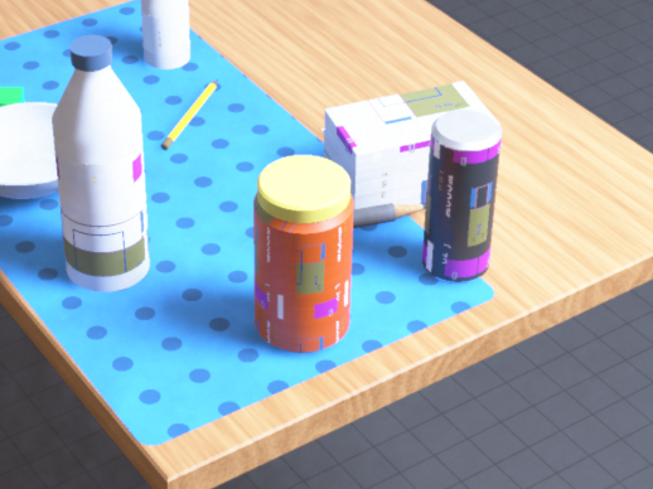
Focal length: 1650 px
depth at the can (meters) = 1.241
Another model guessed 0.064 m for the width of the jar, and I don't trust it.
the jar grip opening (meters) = 0.07
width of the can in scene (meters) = 0.052
